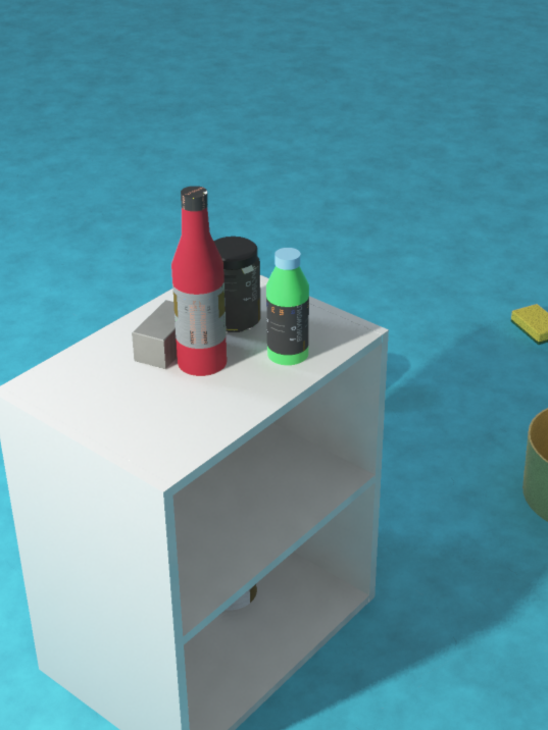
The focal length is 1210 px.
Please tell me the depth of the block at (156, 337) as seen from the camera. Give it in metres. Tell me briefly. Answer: 1.45 metres.
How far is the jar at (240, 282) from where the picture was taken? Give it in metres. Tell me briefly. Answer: Its depth is about 1.49 metres.
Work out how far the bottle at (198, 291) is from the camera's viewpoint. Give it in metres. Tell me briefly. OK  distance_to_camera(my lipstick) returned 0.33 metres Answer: I'd estimate 1.39 metres.
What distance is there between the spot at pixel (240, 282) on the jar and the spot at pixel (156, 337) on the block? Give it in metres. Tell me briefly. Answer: Close to 0.13 metres.
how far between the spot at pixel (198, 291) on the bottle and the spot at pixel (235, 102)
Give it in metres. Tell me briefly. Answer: About 2.08 metres, straight-line.
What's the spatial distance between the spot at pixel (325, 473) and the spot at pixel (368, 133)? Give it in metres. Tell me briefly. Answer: It's about 1.72 metres.
